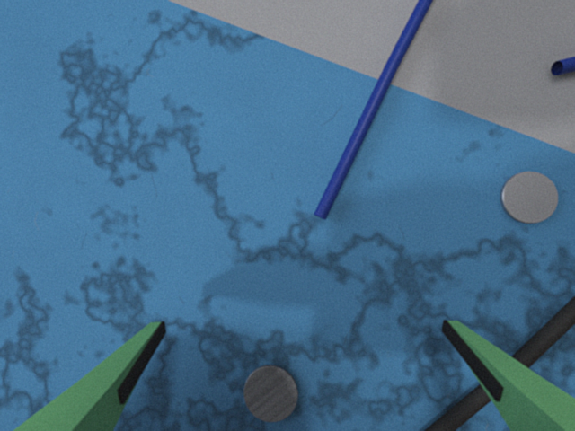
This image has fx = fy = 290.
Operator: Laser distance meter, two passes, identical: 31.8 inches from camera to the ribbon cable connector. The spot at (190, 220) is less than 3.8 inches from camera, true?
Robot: no
